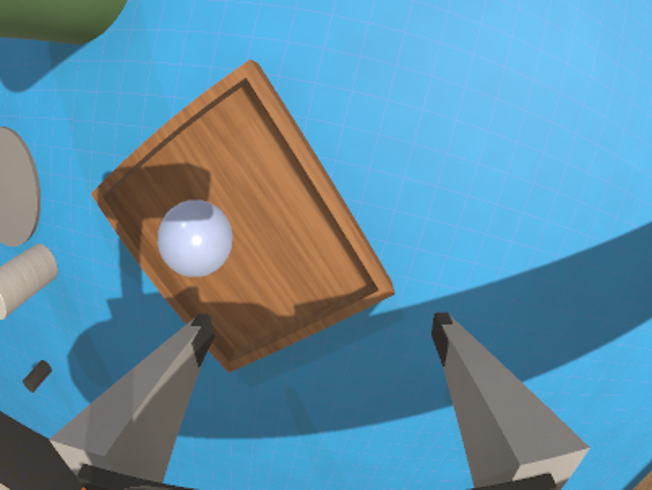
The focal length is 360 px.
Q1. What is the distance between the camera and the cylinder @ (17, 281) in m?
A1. 0.174

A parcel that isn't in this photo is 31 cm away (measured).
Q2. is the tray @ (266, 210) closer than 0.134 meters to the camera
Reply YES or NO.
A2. NO

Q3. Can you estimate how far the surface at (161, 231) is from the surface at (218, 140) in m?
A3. 0.056

